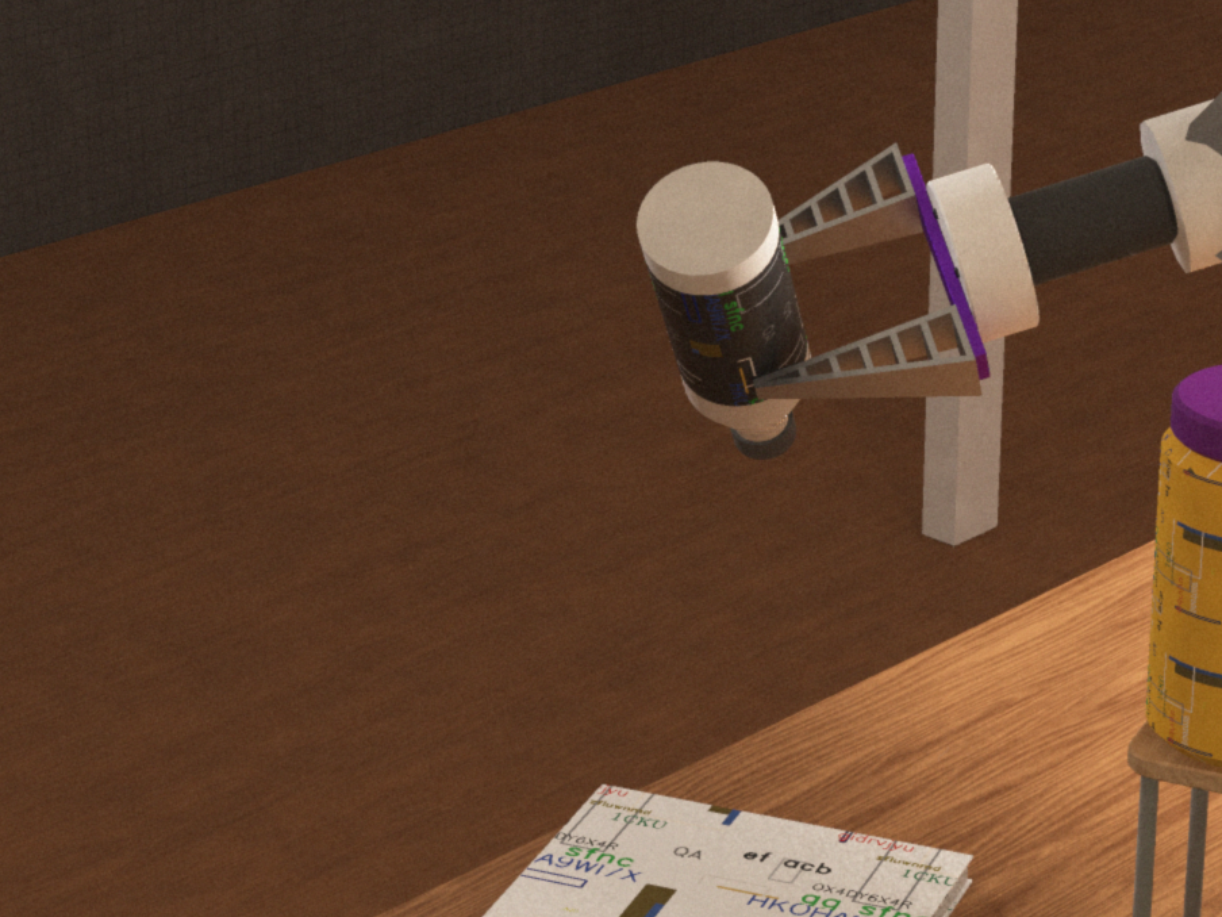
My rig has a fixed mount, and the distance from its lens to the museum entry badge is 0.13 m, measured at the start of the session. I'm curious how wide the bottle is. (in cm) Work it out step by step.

Depth ≈ 162.6 cm
Endpoints: (666, 328), (795, 294)
Span in pixels = √((795 − 666)² + (328 − 294)²) = 133 px
Focal length ≈ 3720 px
Real span = depth × span in pixels / focal length = 162.6 × 133 / 3720 = 5.8 cm
